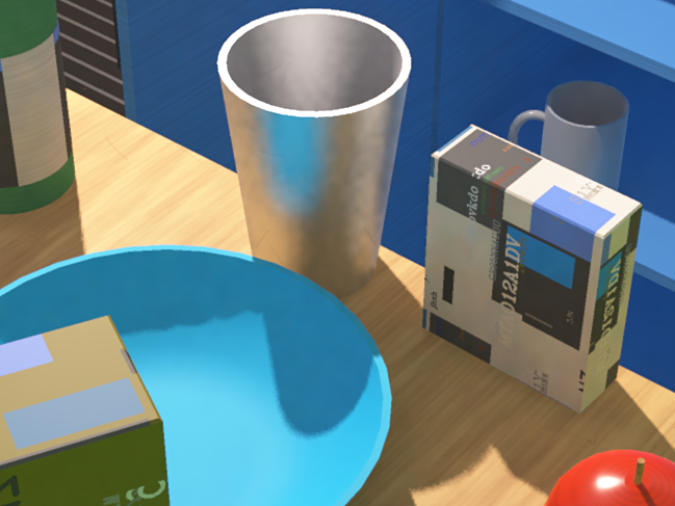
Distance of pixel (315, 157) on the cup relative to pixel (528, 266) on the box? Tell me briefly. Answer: 3.6 in or so.
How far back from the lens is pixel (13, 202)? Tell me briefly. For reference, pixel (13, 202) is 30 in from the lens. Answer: It's 30 in.
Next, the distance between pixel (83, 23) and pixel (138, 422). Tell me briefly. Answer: Straight line: 89.9 in.
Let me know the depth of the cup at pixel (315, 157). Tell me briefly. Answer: It's 26.1 in away.
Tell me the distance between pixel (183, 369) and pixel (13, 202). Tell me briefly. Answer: 5.2 in
